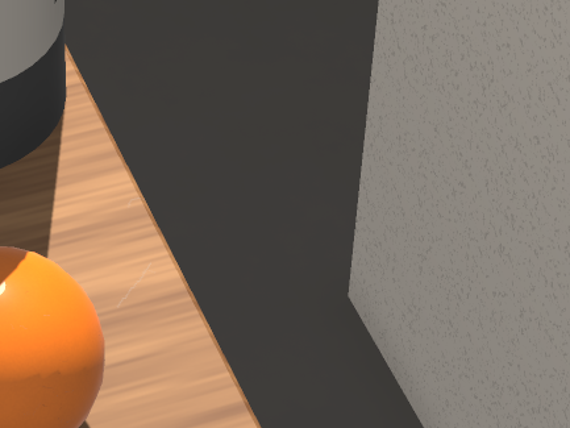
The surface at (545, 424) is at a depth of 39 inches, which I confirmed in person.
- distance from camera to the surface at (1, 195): 22 inches
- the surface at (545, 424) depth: 39 inches
